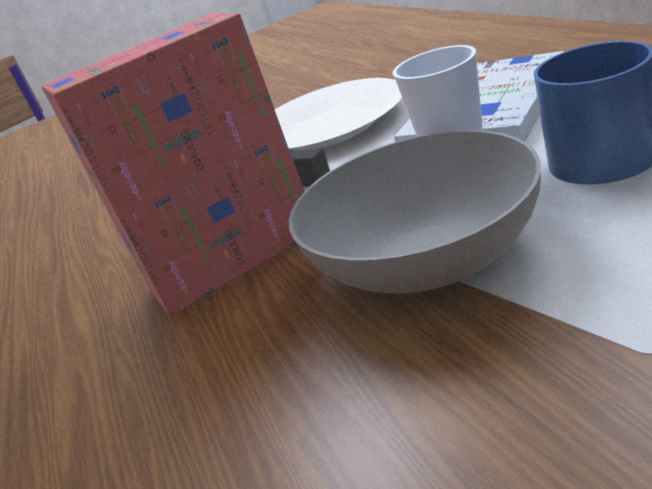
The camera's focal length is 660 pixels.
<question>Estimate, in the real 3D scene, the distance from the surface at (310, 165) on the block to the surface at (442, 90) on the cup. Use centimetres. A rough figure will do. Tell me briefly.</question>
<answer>Straight line: 18 cm.</answer>
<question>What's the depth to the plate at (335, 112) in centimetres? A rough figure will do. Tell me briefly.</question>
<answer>88 cm.</answer>
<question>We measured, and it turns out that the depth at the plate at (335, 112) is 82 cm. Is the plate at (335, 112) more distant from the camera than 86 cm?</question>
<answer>No</answer>
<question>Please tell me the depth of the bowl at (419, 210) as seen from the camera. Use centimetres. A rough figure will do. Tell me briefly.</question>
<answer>Depth: 53 cm.</answer>
